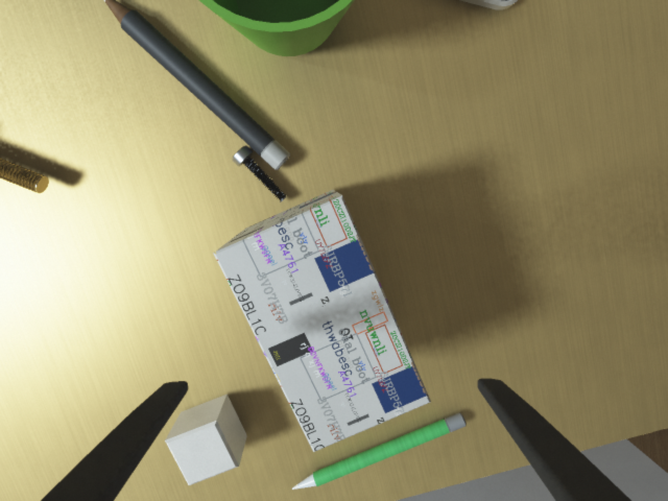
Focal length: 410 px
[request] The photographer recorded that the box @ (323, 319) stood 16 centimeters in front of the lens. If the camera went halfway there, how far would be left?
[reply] 8 centimeters
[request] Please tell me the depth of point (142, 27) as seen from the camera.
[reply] around 19.9 centimeters
